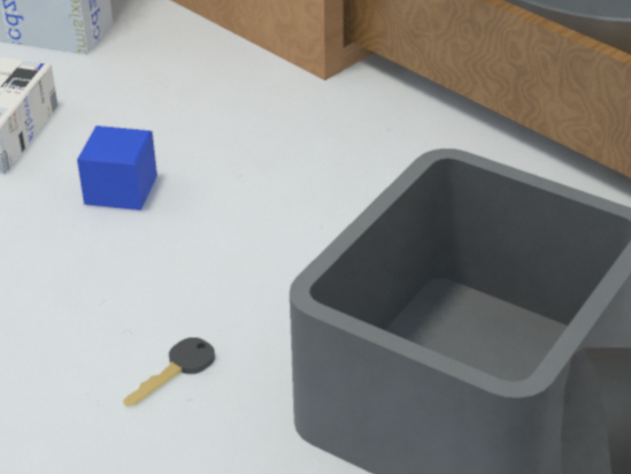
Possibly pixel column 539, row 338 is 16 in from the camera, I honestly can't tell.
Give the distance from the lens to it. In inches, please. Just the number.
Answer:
23.2
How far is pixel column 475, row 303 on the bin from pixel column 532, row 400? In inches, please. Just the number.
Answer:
5.7
